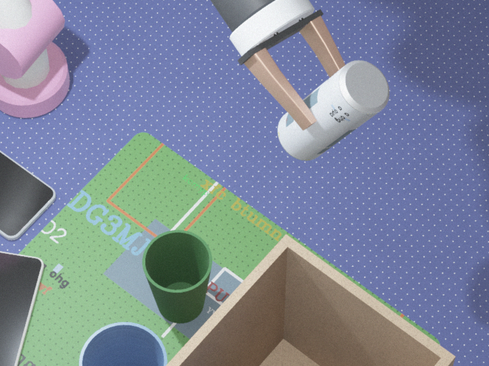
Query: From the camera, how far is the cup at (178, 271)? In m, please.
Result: Roughly 1.76m
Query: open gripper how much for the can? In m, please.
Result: Roughly 0.05m
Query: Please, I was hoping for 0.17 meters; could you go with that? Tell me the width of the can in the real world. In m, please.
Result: Roughly 0.05m
